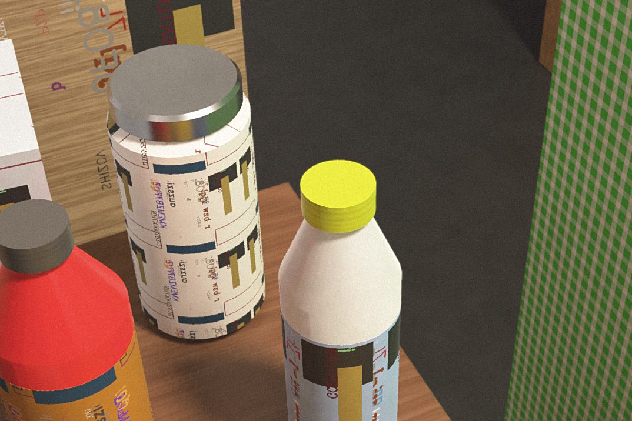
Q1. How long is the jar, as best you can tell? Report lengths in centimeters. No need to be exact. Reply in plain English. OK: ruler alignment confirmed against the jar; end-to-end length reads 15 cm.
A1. 15 cm, going by the figure you gave.

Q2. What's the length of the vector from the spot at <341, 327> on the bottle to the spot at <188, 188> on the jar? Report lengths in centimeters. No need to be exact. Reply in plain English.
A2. I get 11 cm.

